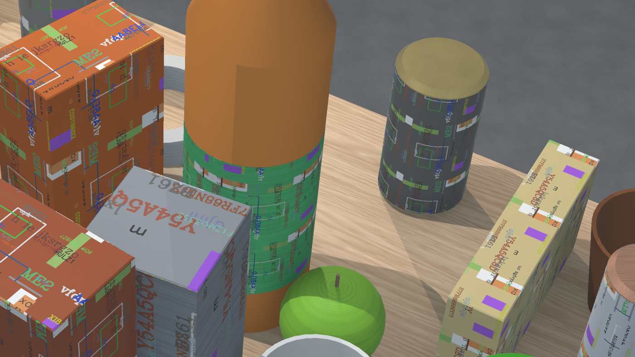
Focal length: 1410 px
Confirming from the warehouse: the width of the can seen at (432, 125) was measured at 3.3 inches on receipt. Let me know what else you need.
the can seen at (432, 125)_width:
3.3 inches
